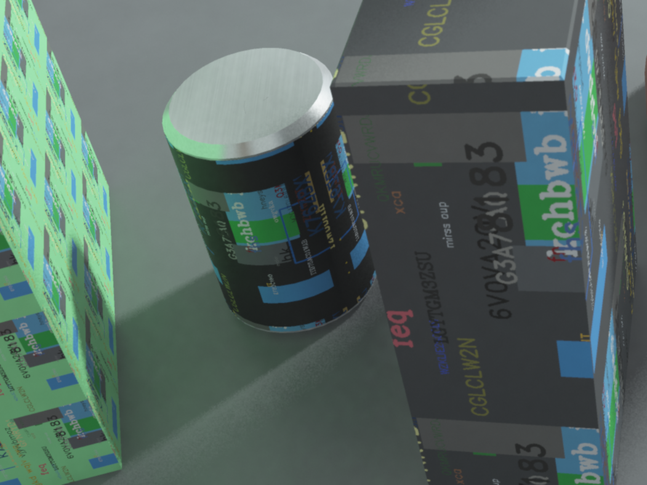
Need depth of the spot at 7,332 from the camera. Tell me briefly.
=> It's 0.474 metres away.
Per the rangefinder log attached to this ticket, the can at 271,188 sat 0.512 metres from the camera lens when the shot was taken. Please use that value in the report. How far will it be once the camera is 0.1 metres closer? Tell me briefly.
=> Going by the figure you gave, it's 0.412 metres.
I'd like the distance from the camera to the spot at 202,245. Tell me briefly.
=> The depth is 0.631 metres.
